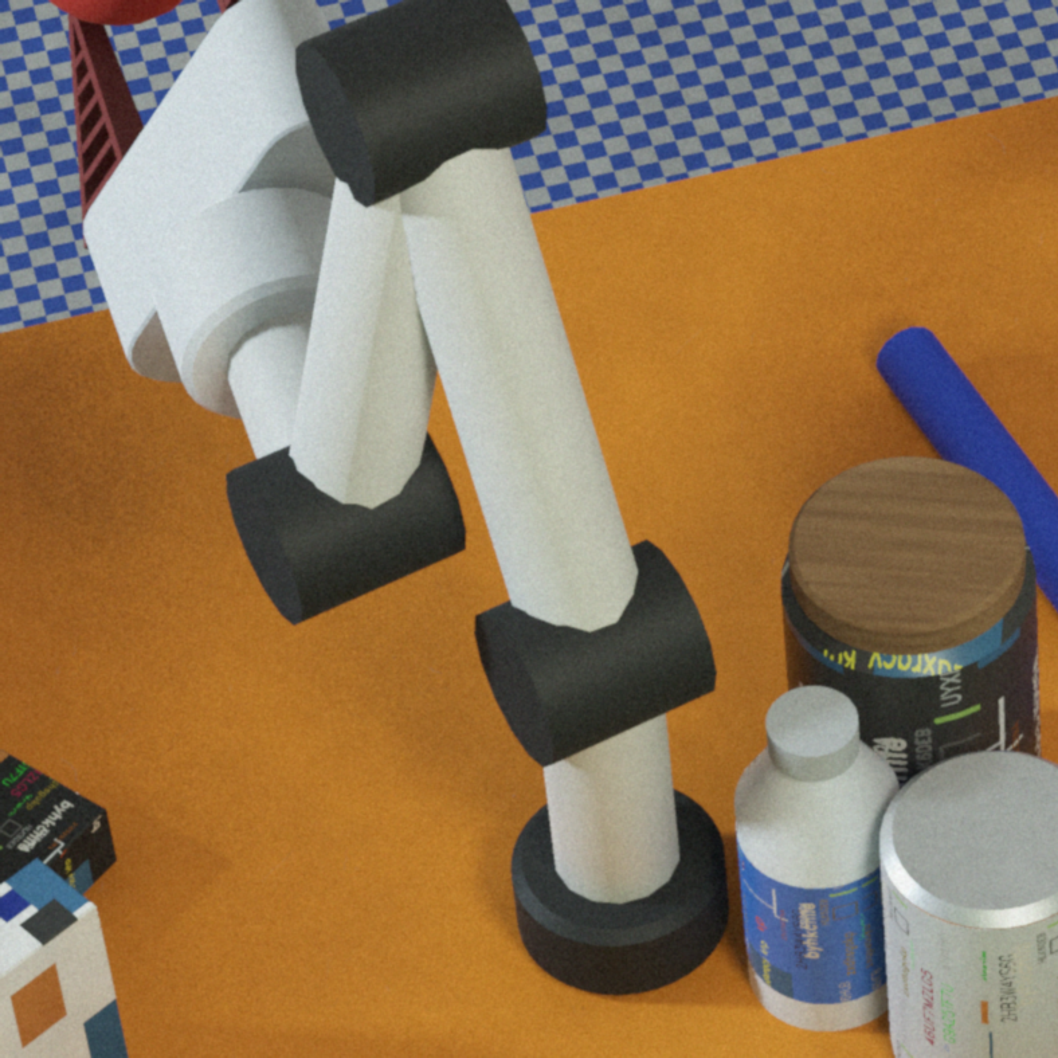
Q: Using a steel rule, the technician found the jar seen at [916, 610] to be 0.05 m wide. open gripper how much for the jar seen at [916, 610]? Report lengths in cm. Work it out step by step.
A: True span = 5.0 cm (from the question)
So the width is 5.0 cm.
